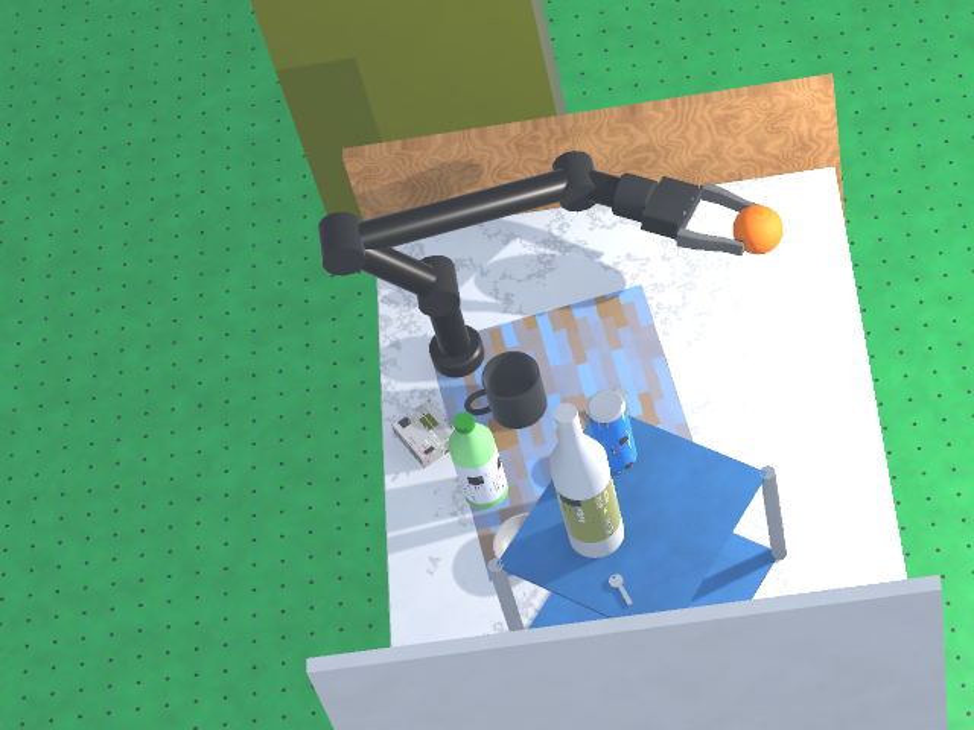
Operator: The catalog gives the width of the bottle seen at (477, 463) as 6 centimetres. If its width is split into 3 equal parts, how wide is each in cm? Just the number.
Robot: 2
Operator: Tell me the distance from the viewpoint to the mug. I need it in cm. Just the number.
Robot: 372
